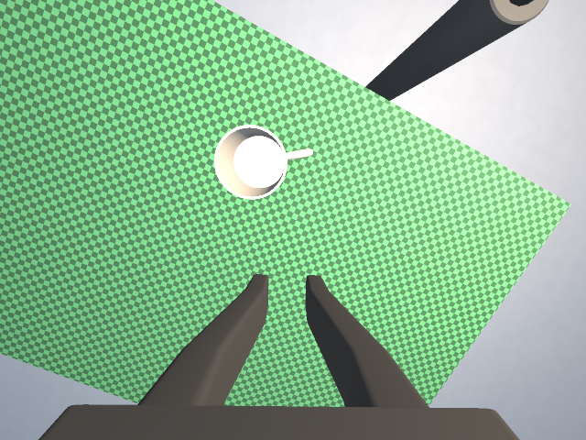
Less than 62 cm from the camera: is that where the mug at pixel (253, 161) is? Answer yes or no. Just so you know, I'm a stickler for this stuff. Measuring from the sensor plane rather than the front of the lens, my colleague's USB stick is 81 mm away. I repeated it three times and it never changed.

yes

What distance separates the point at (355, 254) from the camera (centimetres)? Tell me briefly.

Approximately 46.9 cm.

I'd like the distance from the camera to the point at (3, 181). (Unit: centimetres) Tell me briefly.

Approximately 42.7 cm.

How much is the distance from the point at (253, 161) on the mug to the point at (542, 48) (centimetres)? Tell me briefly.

They're about 138.8 cm apart.

